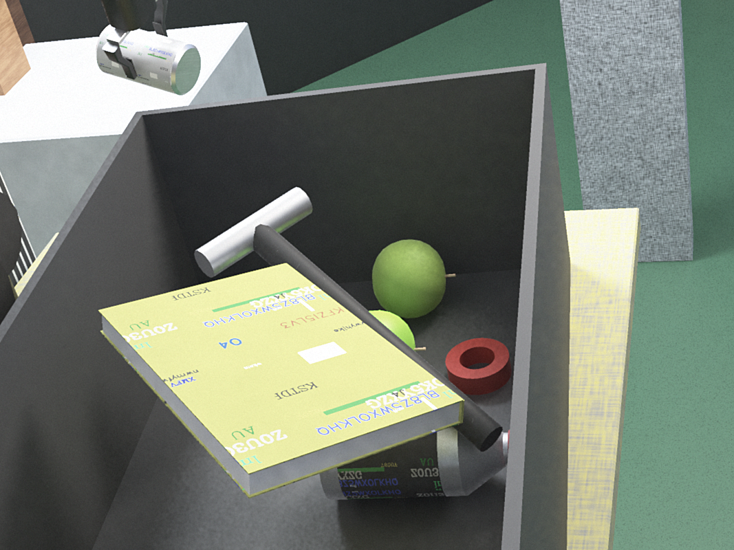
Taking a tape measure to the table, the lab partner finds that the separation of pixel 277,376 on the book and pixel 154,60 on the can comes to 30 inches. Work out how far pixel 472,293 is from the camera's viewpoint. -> The camera is 47.3 inches from pixel 472,293.
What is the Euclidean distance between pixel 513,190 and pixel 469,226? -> 2.4 inches
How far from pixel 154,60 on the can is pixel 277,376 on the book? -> The stated value is 30 inches.
